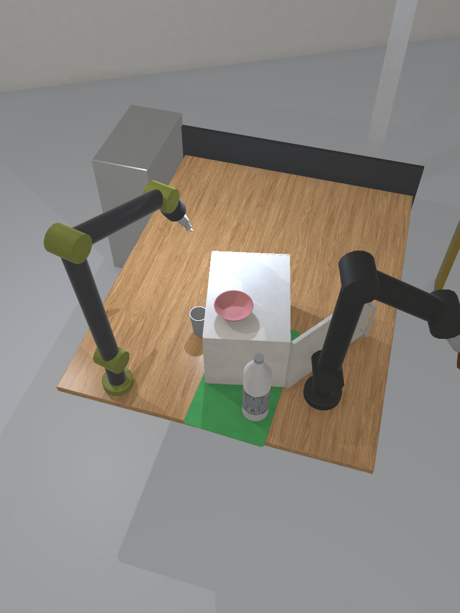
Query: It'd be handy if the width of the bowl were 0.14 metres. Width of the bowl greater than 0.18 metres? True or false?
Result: False.
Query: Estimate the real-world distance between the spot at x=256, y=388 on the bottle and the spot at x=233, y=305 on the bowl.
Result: 0.29 metres.
